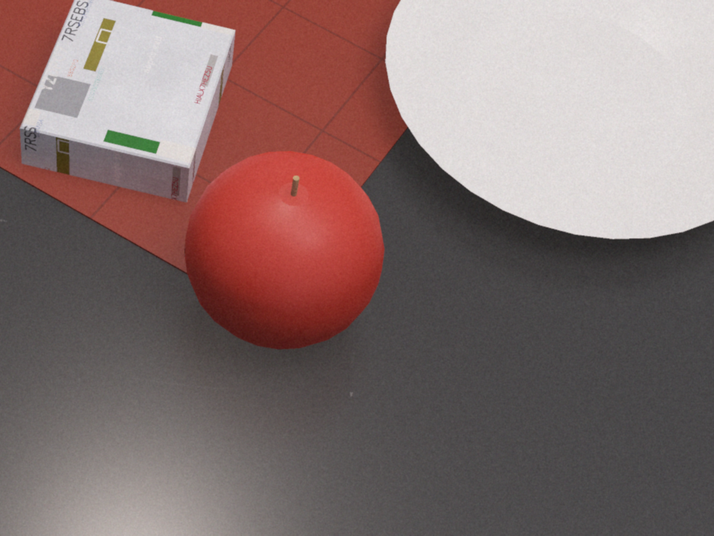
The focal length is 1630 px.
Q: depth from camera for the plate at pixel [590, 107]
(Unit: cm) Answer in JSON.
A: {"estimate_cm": 78.7}
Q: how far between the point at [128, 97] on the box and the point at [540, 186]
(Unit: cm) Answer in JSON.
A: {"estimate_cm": 19}
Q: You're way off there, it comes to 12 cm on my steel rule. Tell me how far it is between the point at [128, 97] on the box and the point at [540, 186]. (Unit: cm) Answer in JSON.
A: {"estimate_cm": 12}
